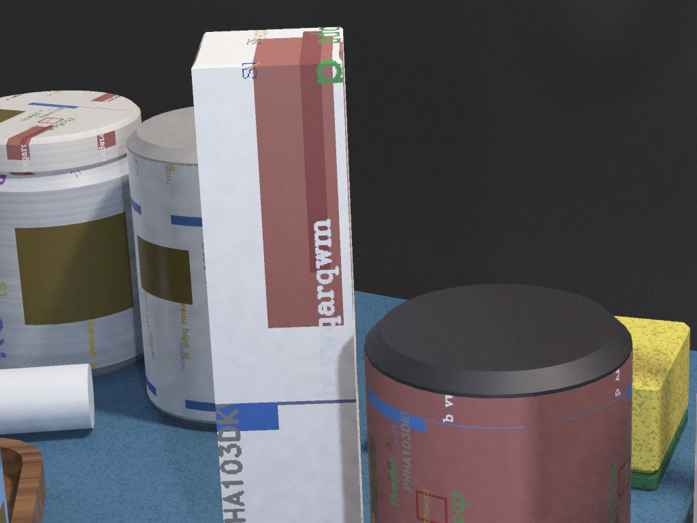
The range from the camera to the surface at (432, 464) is 42.4 cm.
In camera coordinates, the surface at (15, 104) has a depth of 74.6 cm.
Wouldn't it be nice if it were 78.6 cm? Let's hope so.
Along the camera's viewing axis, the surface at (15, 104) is 74.6 cm out.
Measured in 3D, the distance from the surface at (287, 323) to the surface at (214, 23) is 51.1 cm.
